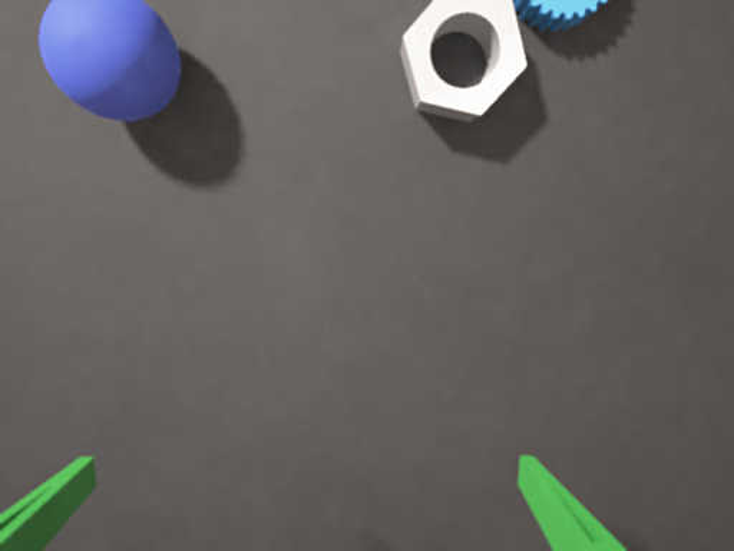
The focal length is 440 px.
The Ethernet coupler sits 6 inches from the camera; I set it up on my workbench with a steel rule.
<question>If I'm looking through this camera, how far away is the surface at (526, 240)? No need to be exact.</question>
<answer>The depth is 7 inches.</answer>
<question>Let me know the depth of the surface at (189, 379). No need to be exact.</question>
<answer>About 8 inches.</answer>
